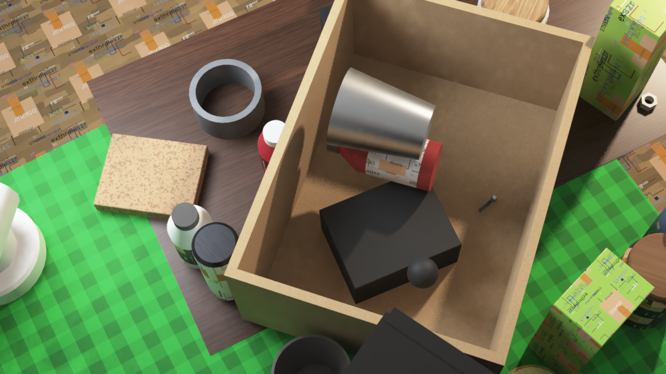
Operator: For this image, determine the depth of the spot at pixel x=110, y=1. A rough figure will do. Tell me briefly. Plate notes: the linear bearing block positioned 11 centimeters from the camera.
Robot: 213 centimeters, roughly.
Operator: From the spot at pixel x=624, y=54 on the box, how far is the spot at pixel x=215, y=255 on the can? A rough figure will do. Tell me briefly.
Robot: About 53 centimeters, straight-line.
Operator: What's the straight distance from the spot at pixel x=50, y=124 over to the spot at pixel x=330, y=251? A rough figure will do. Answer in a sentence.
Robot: I'd say 103 centimeters.
